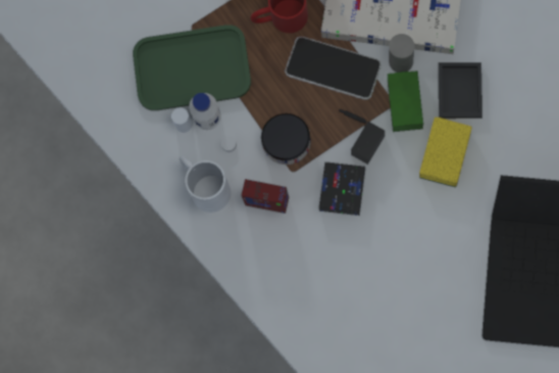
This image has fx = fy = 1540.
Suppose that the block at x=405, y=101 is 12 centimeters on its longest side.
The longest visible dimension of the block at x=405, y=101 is 12 centimeters.
